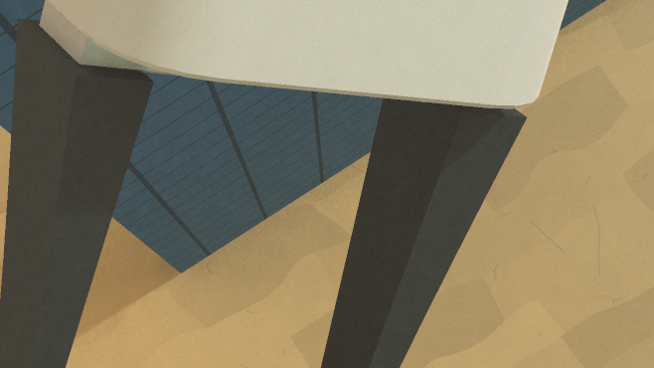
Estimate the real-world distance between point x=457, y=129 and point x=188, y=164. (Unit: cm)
66.4 cm.
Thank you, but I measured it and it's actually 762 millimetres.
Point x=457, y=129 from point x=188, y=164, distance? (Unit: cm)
76.2 cm.
